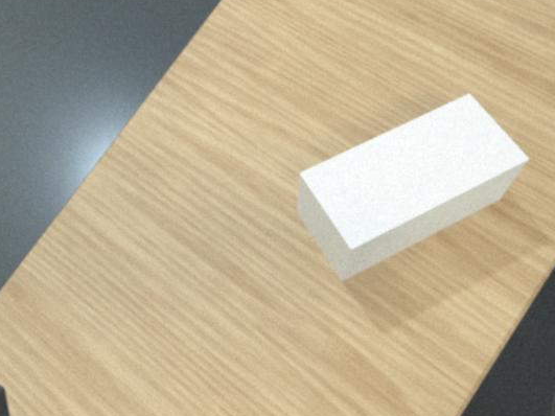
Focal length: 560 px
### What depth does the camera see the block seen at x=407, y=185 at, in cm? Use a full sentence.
The block seen at x=407, y=185 is at a depth of 23.4 centimeters.

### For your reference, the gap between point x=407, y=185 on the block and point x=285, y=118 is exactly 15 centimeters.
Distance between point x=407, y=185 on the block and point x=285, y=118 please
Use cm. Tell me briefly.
Straight-line distance, point x=407, y=185 on the block to point x=285, y=118: 15 centimeters.

